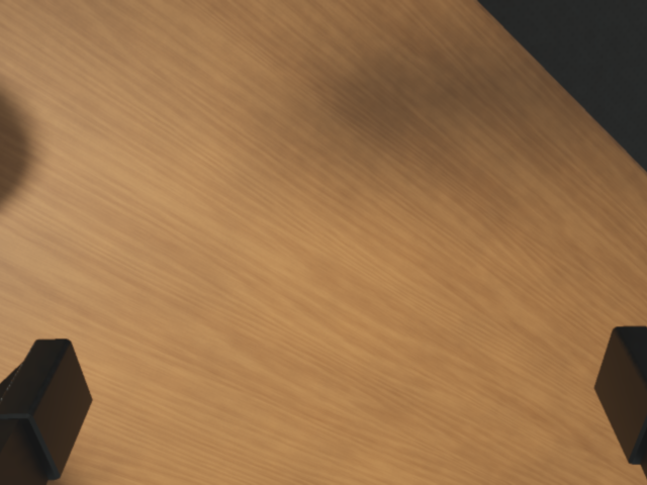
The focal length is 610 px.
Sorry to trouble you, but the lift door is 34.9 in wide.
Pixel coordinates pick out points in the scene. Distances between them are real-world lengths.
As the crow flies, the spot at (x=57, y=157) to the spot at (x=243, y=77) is 3.1 in.
